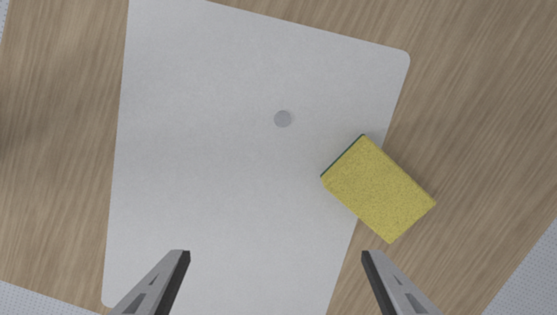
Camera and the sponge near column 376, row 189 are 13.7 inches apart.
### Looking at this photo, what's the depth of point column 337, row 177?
13.5 inches

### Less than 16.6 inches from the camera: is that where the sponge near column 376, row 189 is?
yes

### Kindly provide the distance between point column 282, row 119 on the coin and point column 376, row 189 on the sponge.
4.9 inches

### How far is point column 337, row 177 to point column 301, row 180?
1.9 inches

